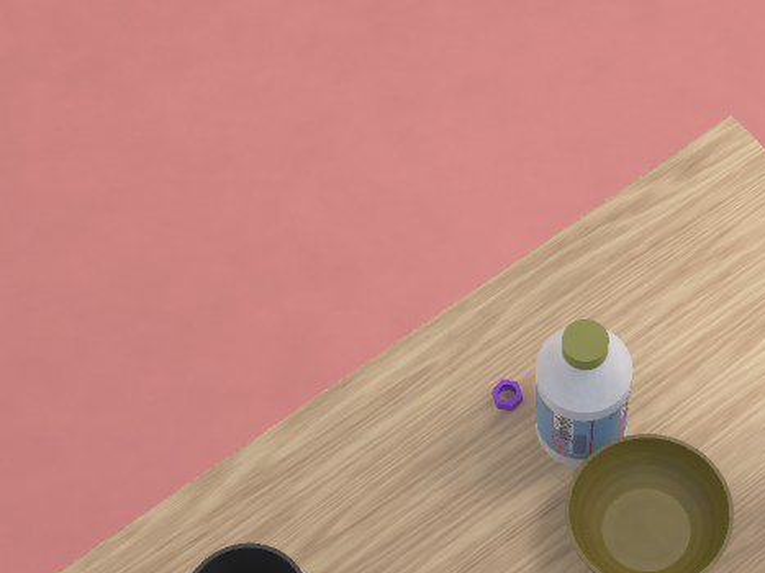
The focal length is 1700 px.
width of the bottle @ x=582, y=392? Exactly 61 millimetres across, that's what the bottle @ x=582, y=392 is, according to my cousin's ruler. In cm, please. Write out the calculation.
Real size = 6.1 cm (your figure)
Answer: 6.1 cm
